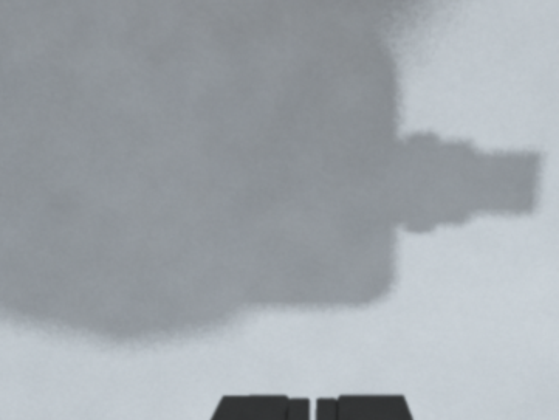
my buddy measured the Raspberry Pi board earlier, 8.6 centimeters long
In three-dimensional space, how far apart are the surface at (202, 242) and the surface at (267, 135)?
2.3 centimeters

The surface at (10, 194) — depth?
14.2 centimeters

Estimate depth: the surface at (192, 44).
12.6 centimeters

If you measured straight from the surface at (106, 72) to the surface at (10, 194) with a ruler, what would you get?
2.7 centimeters

